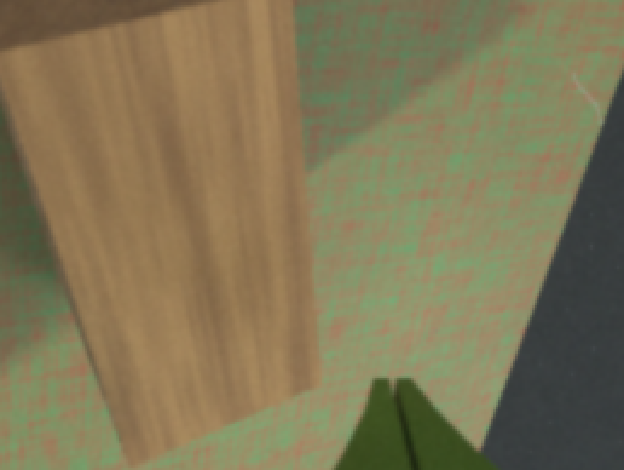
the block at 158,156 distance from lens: 98 millimeters.
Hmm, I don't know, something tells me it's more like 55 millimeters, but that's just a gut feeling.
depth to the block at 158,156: 98 millimeters.
